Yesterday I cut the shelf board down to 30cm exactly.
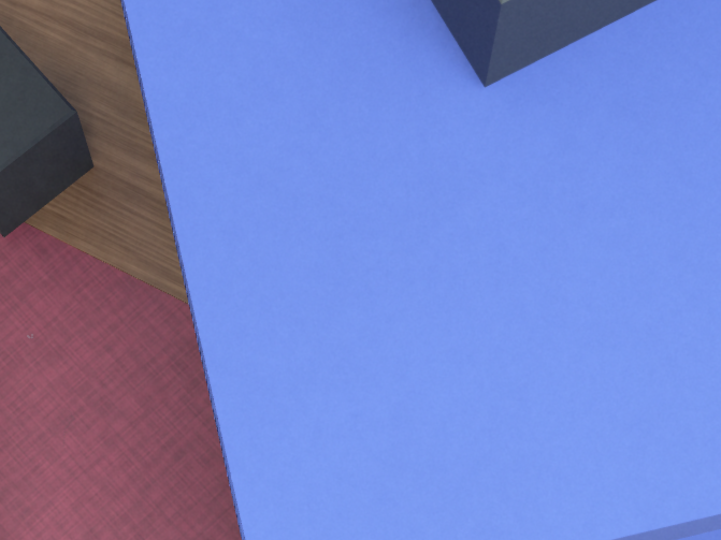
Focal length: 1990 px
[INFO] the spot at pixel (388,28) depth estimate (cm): 25
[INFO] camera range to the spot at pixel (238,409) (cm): 24
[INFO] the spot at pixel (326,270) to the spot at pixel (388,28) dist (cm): 3
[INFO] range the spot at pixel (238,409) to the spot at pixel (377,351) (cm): 2
